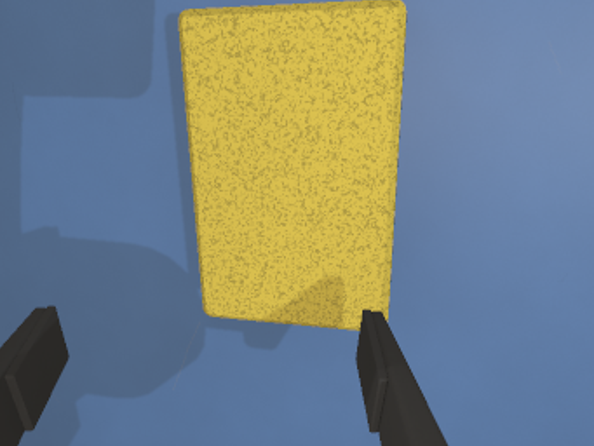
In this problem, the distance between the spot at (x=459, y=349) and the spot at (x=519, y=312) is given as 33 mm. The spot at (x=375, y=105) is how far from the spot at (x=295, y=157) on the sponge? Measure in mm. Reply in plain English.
A string stretched from the spot at (x=295, y=157) on the sponge to the spot at (x=375, y=105) would measure 35 mm.

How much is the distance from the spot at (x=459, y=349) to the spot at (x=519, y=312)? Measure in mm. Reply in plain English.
The Euclidean distance from the spot at (x=459, y=349) to the spot at (x=519, y=312) measures 33 mm.

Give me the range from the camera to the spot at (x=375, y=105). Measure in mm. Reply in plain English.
Measured from the camera, the spot at (x=375, y=105) is 180 mm away.

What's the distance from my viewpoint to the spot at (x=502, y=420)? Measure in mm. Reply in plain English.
The camera sees the spot at (x=502, y=420) at a depth of 247 mm.

